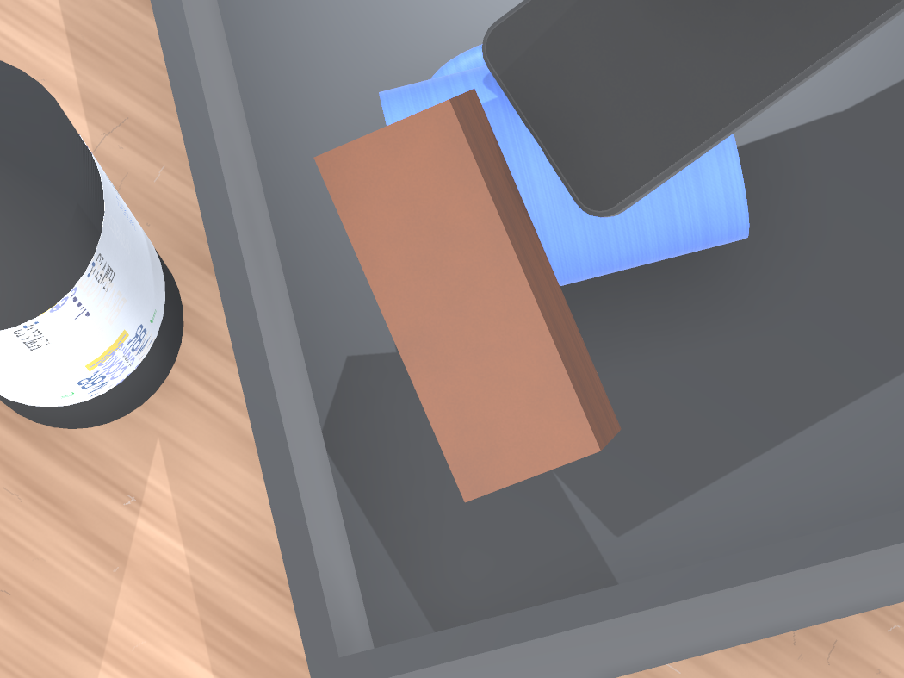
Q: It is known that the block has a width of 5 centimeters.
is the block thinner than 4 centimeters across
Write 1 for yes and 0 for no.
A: 0
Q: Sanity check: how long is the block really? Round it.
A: about 11 centimeters
